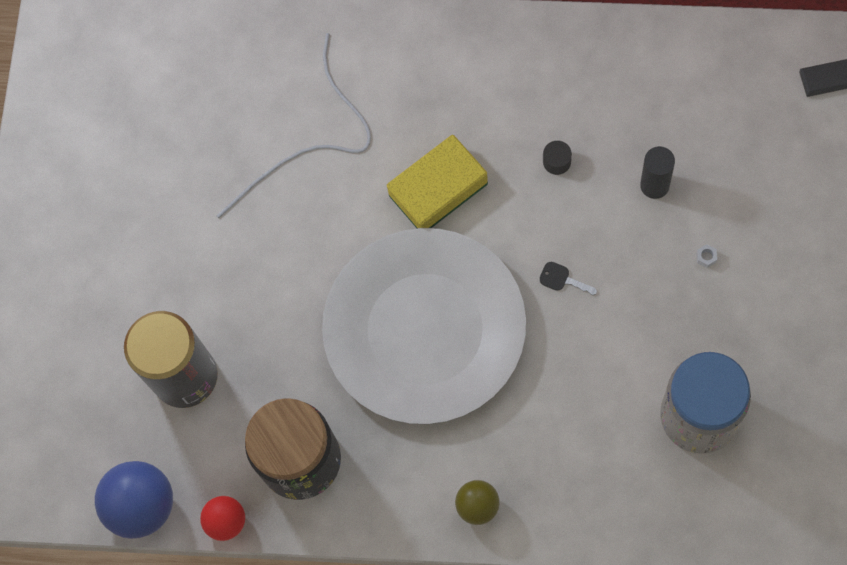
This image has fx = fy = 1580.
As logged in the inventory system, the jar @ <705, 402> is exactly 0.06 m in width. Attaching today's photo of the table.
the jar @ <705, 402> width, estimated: 0.06 m
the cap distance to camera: 1.29 m
